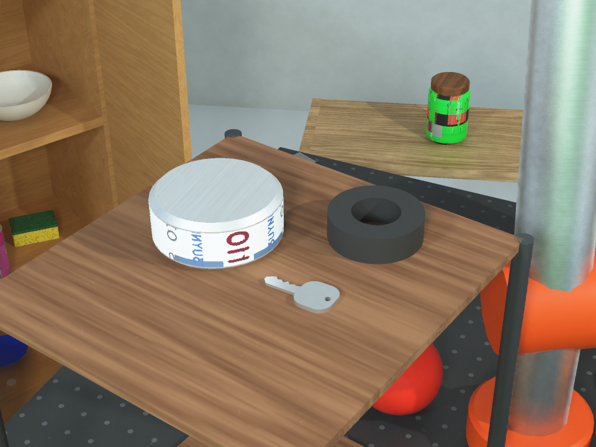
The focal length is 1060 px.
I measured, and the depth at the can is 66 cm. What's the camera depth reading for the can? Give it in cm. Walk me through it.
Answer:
Distance from the camera = 66.0 cm (given)
There's nothing to calculate: the depth is 66.0 cm.
